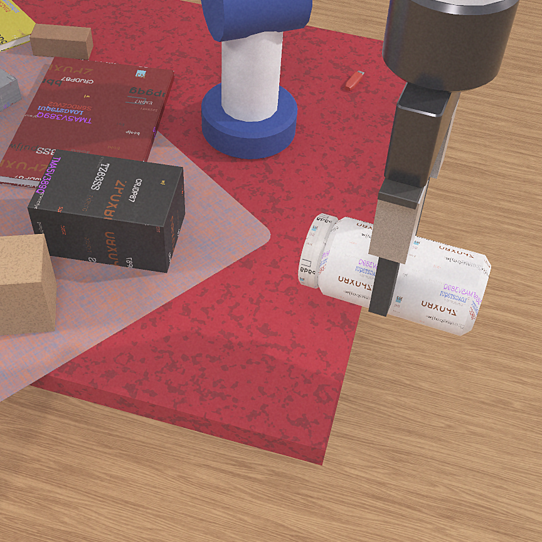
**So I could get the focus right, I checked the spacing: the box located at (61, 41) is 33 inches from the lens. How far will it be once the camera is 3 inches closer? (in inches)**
30

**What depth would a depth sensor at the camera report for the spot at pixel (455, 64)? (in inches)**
15

